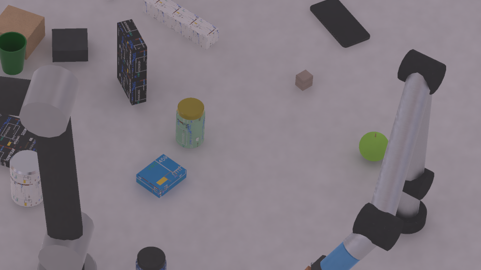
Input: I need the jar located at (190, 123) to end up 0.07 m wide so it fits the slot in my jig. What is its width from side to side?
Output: roughly 0.06 m
